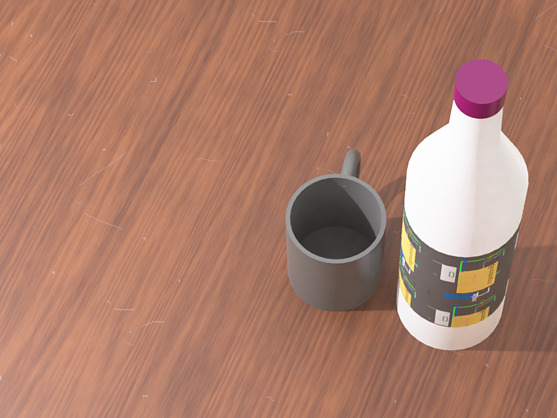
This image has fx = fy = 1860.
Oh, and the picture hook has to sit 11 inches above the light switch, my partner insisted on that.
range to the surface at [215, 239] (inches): 53
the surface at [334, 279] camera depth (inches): 50
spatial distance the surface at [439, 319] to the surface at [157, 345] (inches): 8
